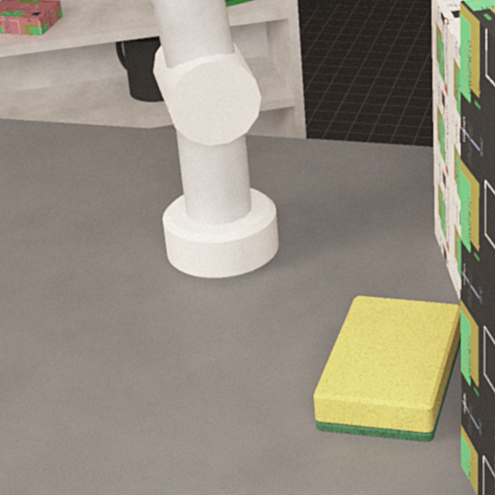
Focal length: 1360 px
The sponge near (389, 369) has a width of 0.072 m.
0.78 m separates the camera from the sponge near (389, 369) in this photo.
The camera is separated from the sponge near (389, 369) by 0.78 m.
